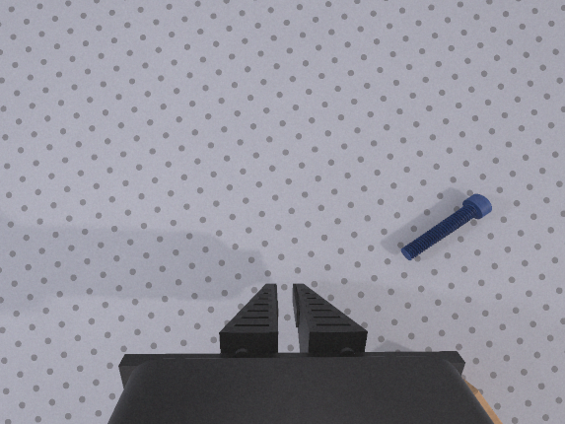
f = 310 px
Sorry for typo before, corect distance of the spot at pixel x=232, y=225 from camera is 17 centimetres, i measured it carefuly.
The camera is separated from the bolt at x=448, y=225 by 16.3 centimetres.
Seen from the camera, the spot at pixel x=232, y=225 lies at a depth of 17 centimetres.
